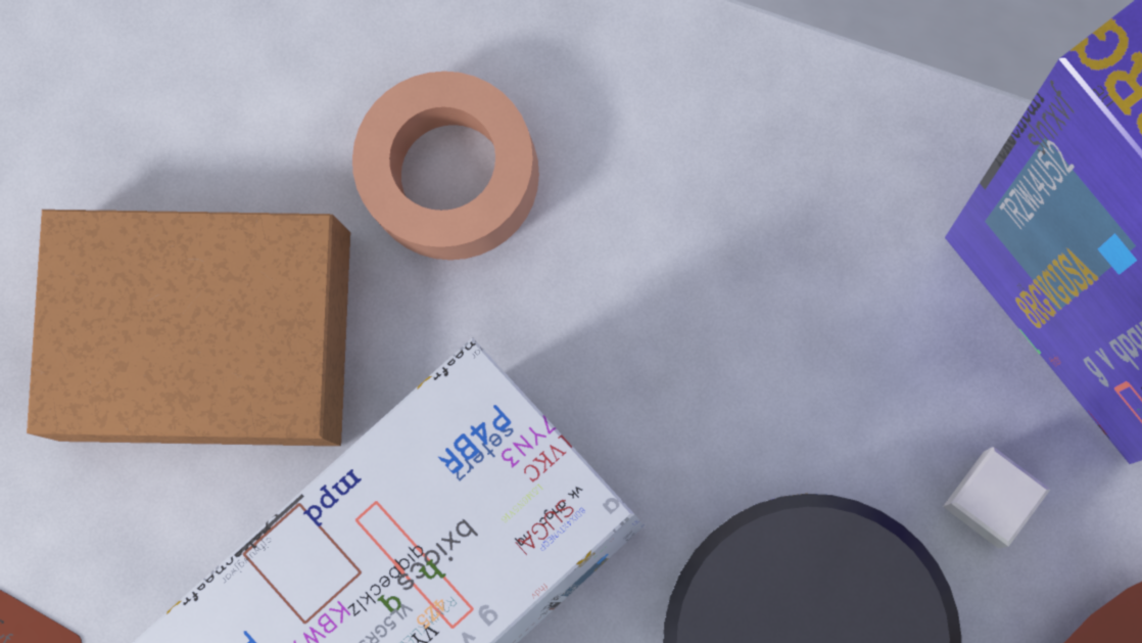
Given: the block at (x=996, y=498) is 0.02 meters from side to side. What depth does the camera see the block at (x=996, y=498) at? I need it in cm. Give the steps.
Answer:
Physical span ≈ 2.0 cm (your figure)
Edge pixels: (967, 475), (1027, 521)
Apparent span = √((1027 − 967)² + (521 − 475)²) = 76 px
Focal length ≈ 1640 px
Depth = focal length × physical span / apparent span = 1640 × 2.0 / 76 = 43.2 cm
